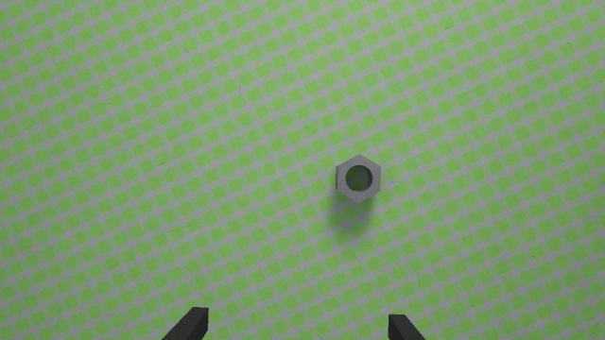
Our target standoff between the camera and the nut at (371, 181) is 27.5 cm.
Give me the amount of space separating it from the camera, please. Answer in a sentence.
The nut at (371, 181) is at a depth of 22.6 cm.
